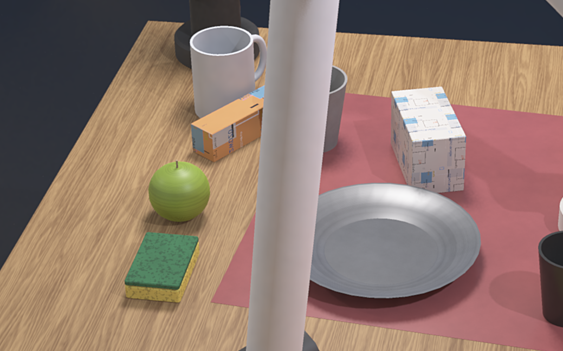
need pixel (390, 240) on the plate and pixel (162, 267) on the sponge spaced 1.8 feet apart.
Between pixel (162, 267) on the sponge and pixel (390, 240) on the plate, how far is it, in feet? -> About 0.9 feet
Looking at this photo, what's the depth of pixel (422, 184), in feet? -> About 5.7 feet
